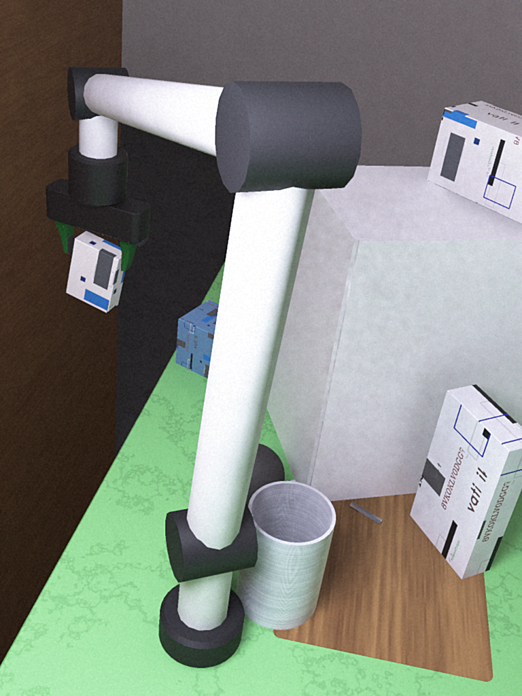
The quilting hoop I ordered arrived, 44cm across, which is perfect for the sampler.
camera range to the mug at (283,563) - 71.2cm
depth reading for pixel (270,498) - 76.7cm
